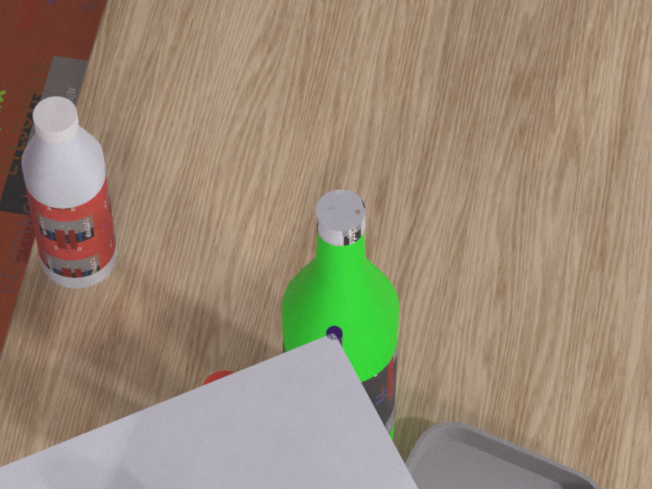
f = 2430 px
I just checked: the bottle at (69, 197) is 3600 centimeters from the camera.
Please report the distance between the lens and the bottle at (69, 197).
It looks closer to 168.9 centimeters, so I'd double-check that 3600 centimeters.
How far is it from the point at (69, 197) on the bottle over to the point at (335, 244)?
approximately 28.5 centimeters
